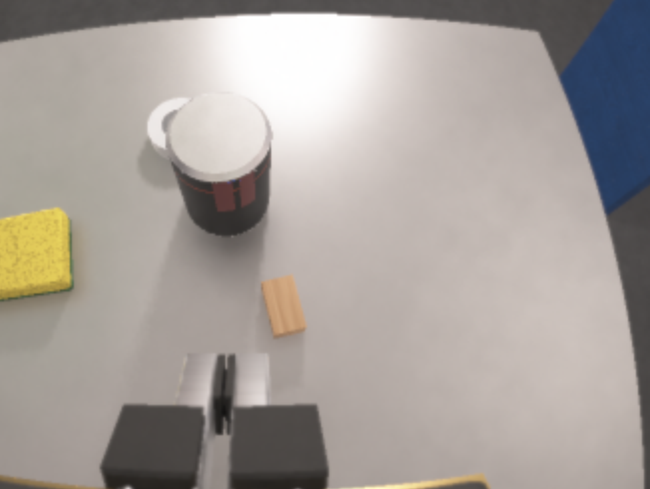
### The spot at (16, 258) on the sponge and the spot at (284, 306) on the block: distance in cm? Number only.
22.9

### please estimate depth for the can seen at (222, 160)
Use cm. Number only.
31.3

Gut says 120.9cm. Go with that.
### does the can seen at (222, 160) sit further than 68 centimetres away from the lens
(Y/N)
N

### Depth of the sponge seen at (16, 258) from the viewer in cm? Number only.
35.2

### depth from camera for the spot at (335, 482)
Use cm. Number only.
35.4

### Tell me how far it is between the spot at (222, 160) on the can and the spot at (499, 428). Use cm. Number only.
31.2

